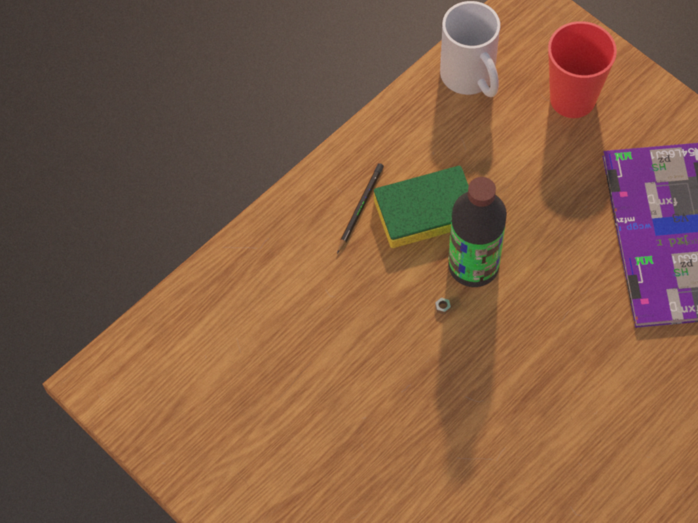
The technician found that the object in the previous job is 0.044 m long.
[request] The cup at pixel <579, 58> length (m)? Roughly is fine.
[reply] 0.1 m
